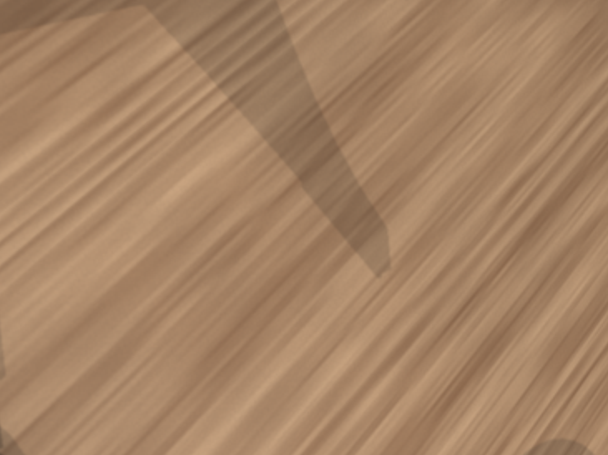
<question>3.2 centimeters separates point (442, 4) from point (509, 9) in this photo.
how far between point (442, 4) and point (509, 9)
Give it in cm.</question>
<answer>3.2 centimeters, as you mentioned.</answer>
